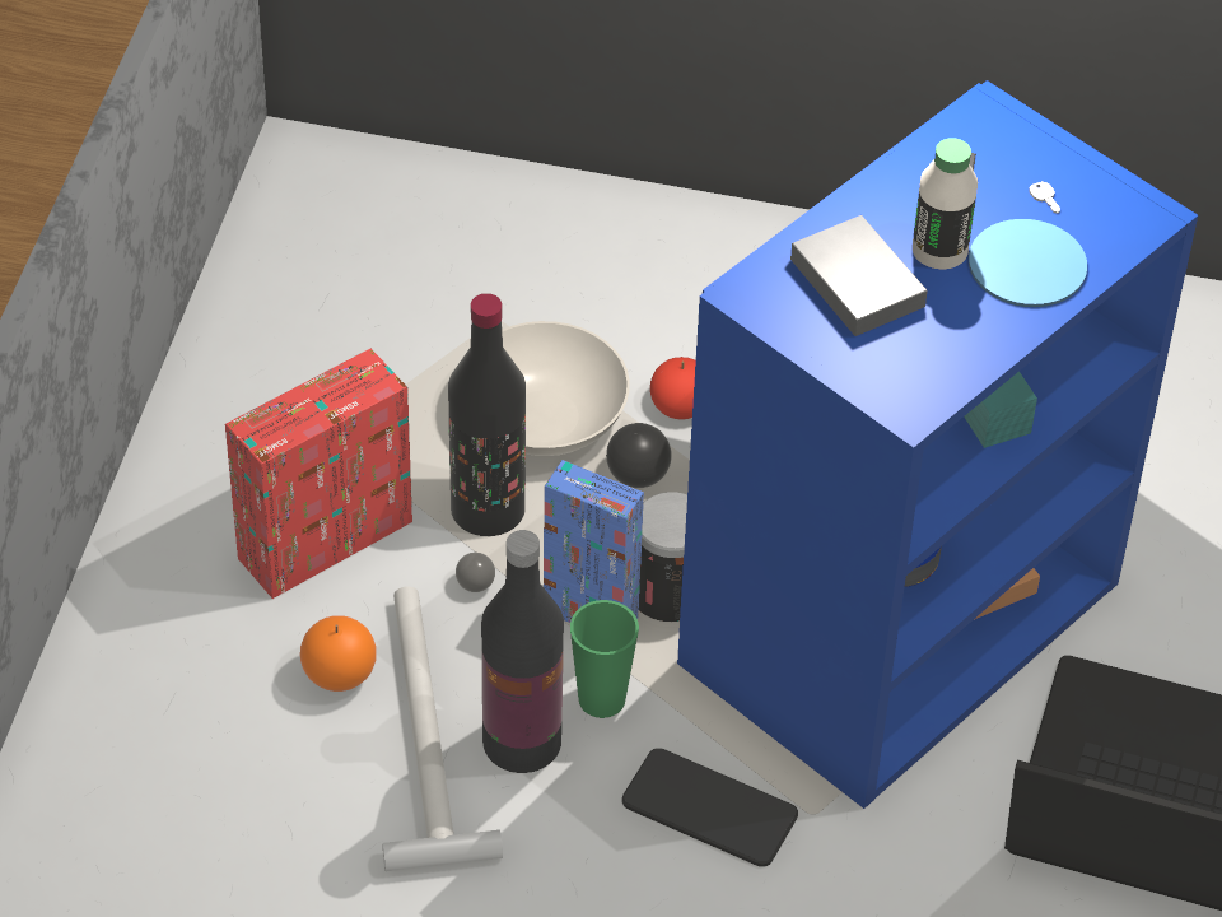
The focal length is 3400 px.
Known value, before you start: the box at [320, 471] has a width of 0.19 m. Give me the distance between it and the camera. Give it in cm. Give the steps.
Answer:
Real size ~ 19.0 cm (your figure)
Edge pixels: (234, 518), (408, 428)
Size in pixels = sqrt((408 - 234)**2 + (518 - 428)**2) = 196 px
Distance from the camera = focal length * real size / size in pixels = 3400 * 19.0 / 196 = 329.6 cm
